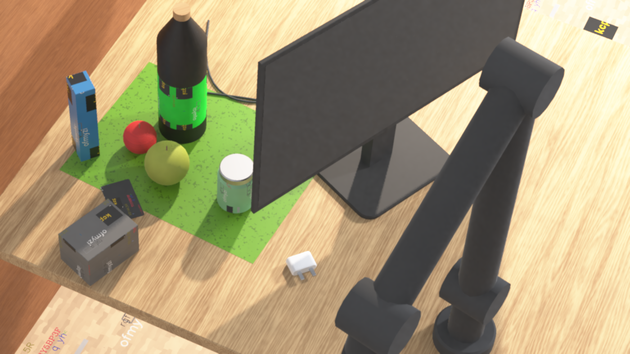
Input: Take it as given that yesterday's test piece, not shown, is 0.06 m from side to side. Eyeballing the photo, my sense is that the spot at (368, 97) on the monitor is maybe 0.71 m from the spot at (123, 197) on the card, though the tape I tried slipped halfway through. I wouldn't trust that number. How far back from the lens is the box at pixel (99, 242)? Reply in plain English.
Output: The depth is 2.76 m.
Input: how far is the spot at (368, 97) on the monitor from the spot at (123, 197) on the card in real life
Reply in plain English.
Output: That's roughly 0.48 m.
